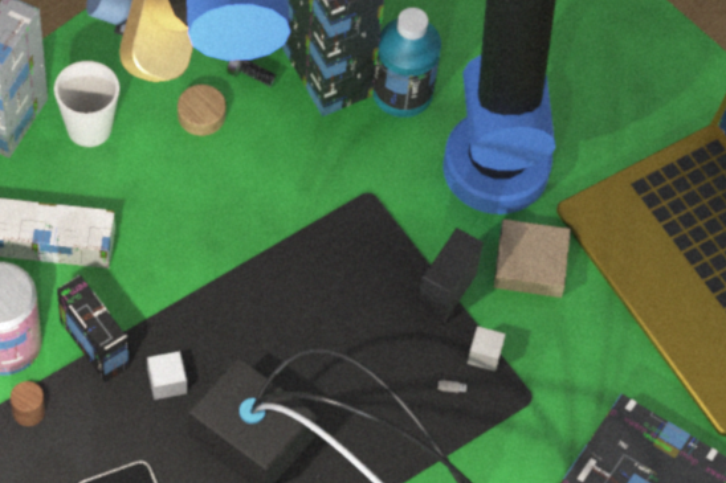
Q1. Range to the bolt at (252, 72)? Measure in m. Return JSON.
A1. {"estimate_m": 2.63}

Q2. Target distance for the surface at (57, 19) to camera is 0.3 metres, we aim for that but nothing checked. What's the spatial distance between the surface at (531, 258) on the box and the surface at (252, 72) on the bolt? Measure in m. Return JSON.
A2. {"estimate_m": 0.36}

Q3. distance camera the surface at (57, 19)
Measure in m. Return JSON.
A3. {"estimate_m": 3.4}

